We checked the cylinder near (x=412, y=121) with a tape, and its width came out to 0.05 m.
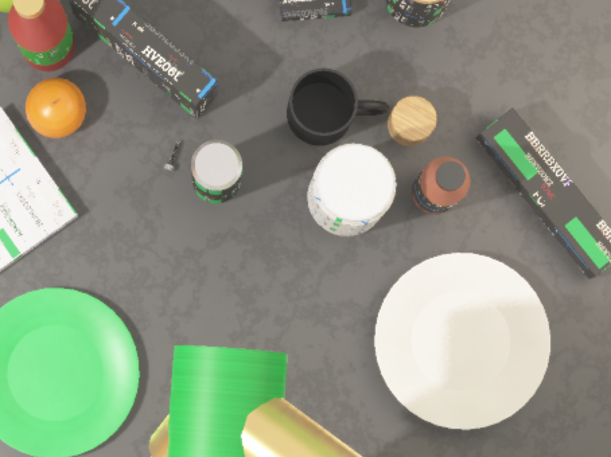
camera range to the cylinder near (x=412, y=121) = 2.08 m
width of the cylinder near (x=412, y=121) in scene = 0.05 m
